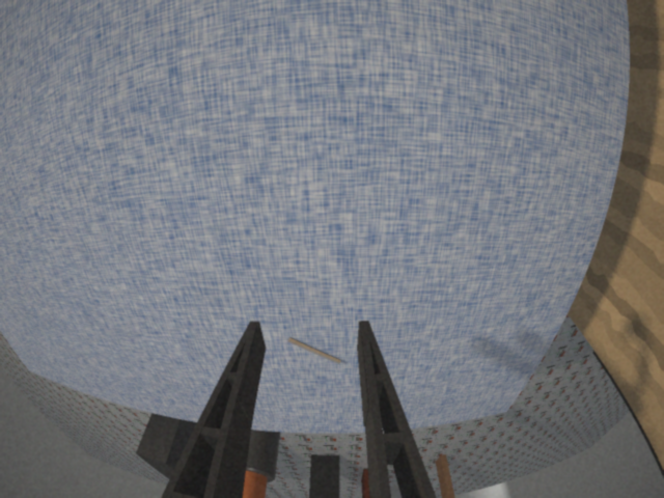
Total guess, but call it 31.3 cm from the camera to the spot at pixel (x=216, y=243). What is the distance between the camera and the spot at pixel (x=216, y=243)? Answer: 19.1 cm
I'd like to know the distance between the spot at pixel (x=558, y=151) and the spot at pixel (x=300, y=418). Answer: 35.9 cm
